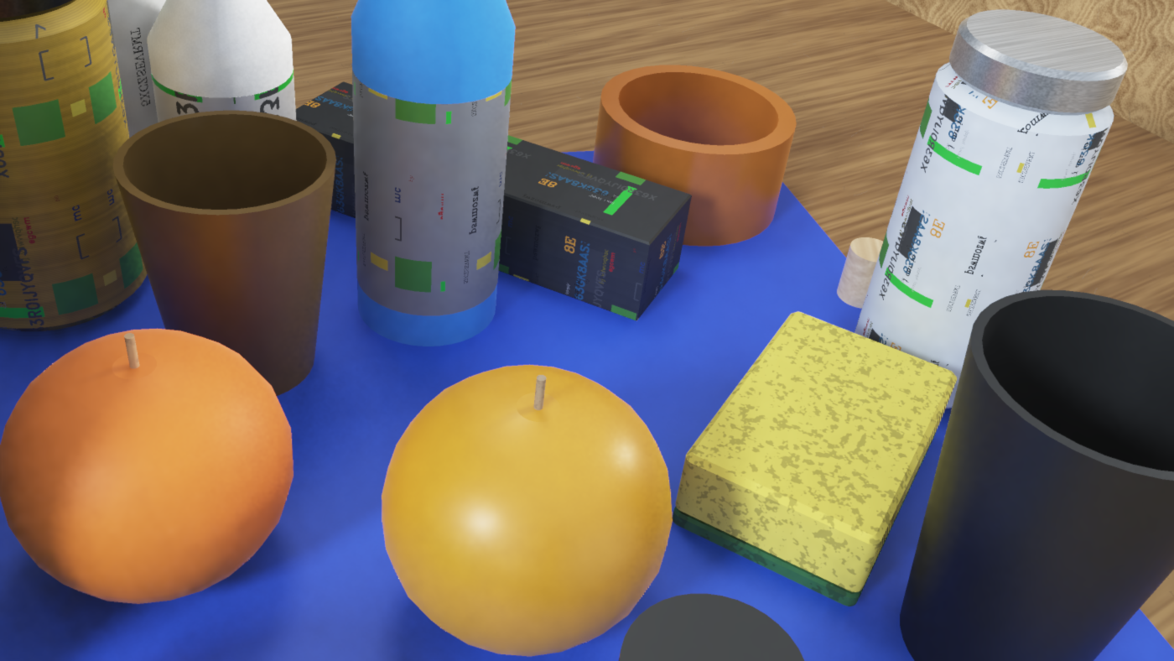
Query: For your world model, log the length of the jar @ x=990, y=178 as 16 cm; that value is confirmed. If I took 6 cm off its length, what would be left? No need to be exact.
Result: 10 cm
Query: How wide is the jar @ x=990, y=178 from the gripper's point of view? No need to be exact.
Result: 7 cm
